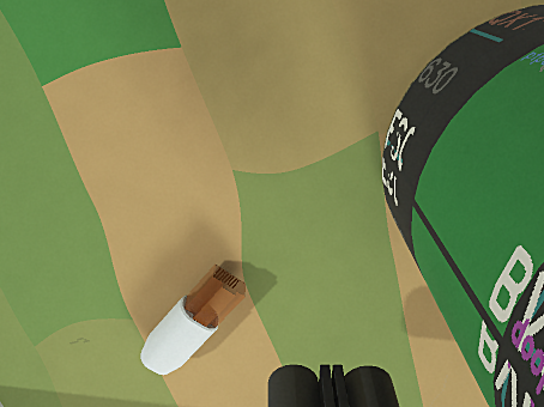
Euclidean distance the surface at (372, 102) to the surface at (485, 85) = 0.039 m
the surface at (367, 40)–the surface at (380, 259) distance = 0.064 m
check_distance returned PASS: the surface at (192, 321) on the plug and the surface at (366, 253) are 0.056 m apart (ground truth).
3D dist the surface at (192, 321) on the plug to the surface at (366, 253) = 0.056 m
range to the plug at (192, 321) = 0.148 m
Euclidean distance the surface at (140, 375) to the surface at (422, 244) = 0.116 m
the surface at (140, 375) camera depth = 0.172 m
